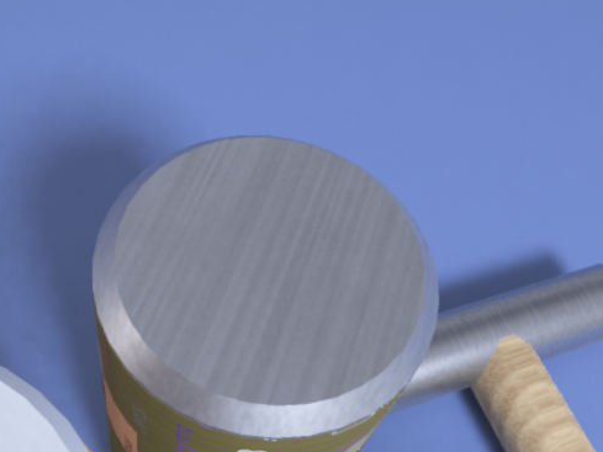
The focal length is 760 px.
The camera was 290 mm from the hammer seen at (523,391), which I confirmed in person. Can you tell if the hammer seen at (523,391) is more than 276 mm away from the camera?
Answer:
yes
